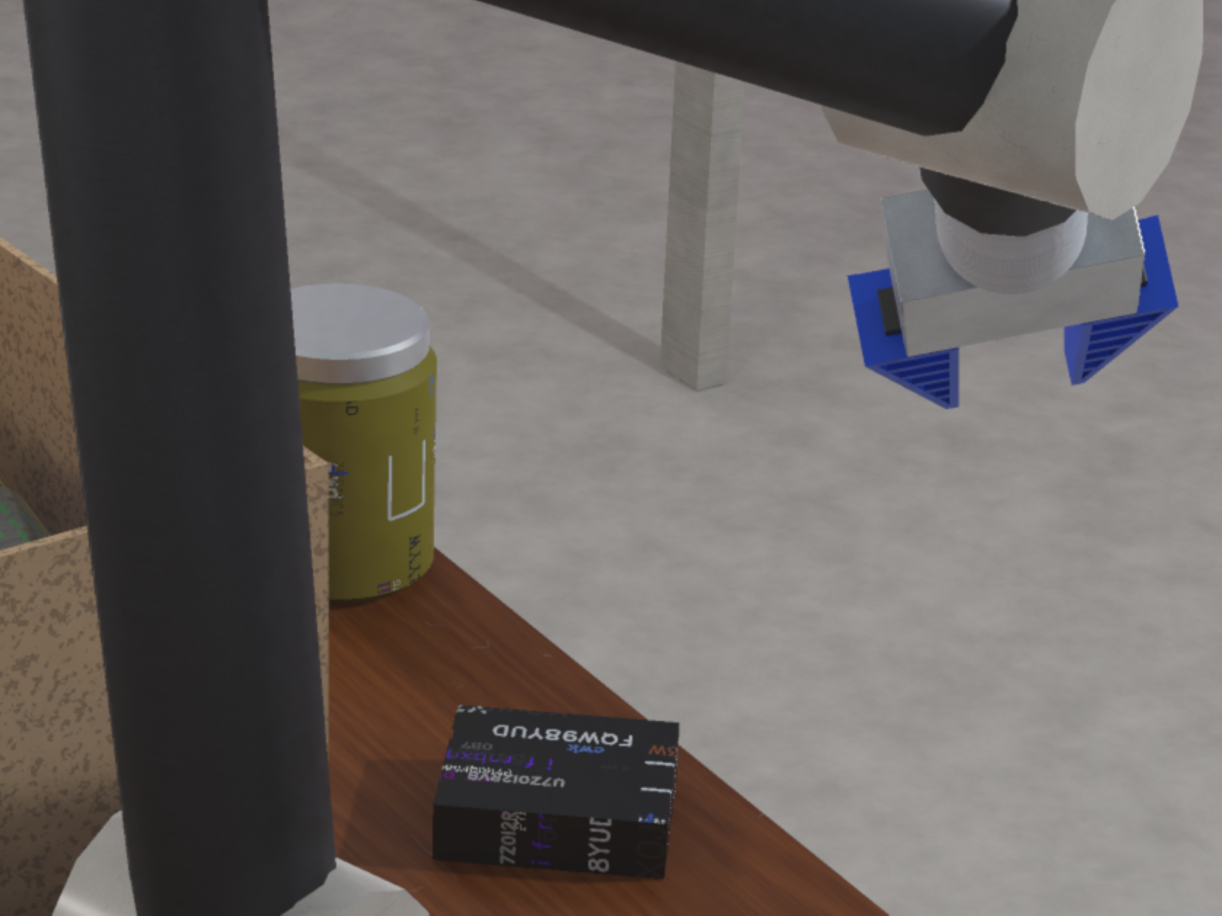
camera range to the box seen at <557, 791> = 121 cm.
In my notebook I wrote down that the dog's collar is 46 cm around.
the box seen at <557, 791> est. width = 9 cm.
